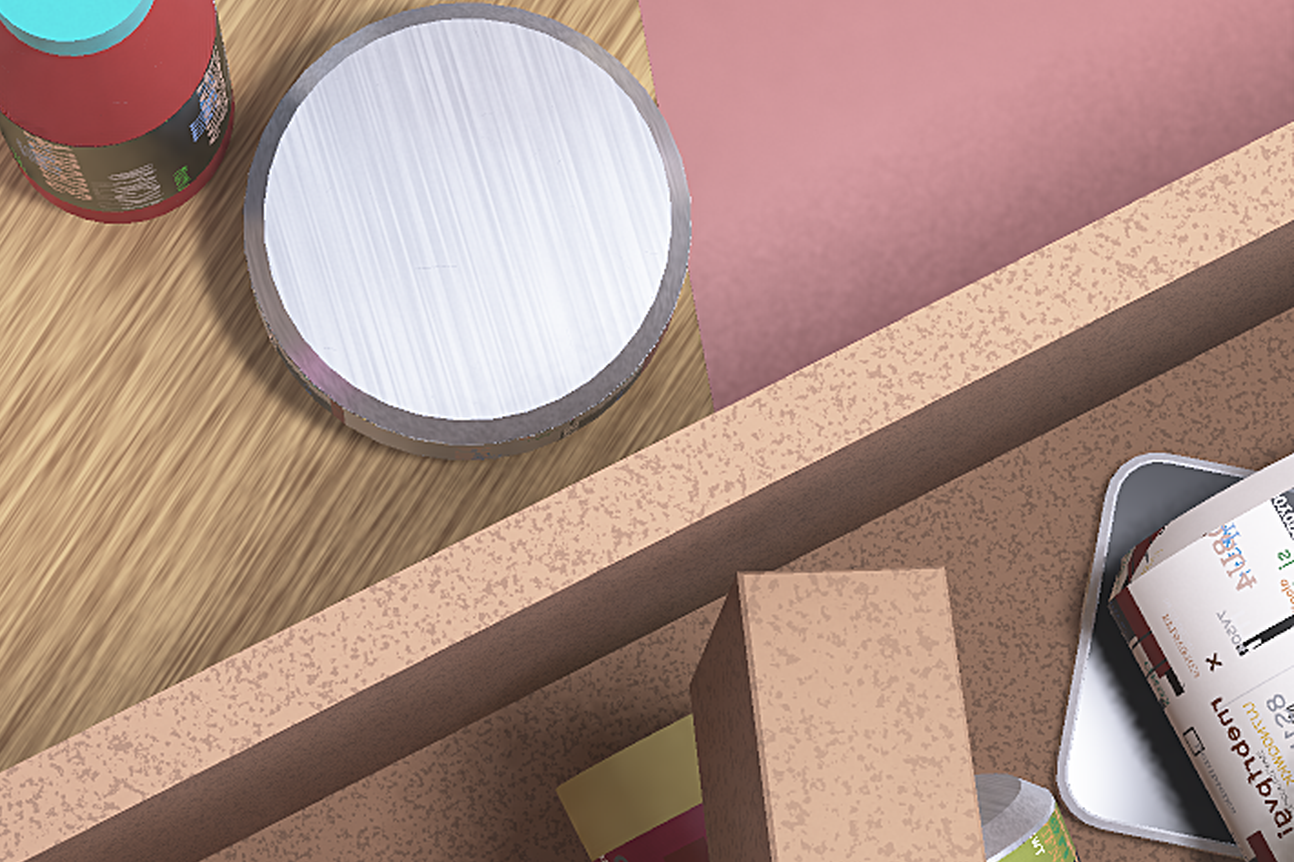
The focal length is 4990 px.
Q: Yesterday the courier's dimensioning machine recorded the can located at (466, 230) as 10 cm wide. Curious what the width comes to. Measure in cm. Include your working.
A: True size ≈ 10.0 cm, as given
No estimate is needed, so the answer is 10.0 cm.
